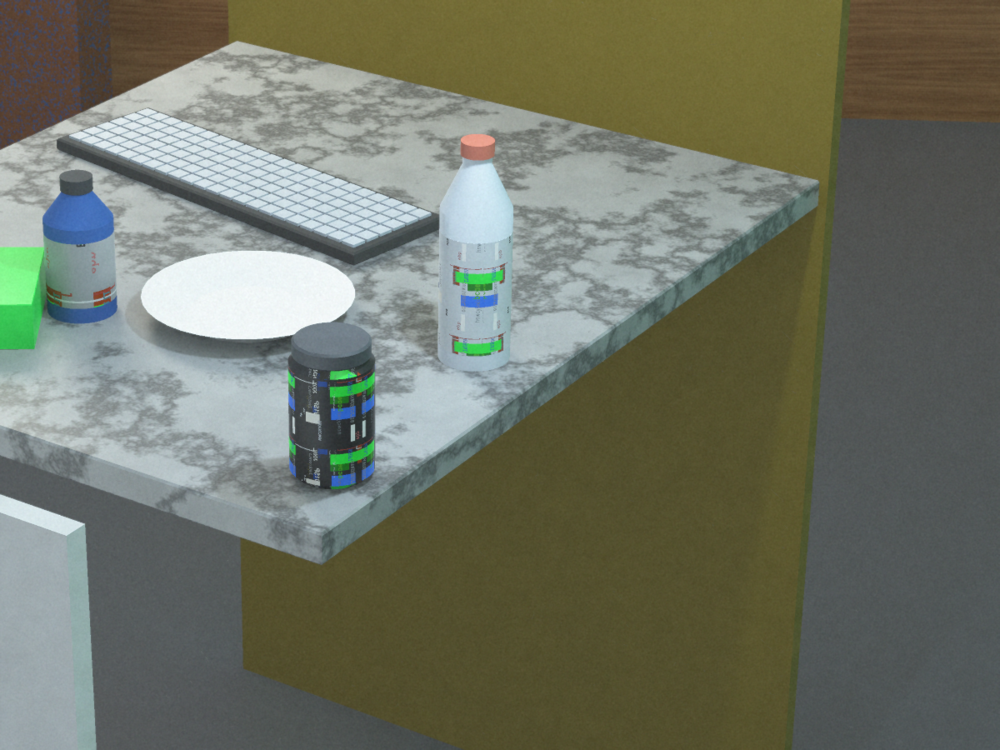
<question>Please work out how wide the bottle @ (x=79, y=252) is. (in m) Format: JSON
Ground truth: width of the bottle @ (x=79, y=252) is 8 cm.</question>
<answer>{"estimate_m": 0.08}</answer>
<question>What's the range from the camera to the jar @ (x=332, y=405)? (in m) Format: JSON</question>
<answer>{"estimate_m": 2.9}</answer>
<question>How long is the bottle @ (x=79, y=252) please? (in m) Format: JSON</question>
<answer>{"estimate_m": 0.18}</answer>
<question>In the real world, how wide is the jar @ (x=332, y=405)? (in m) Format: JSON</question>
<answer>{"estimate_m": 0.09}</answer>
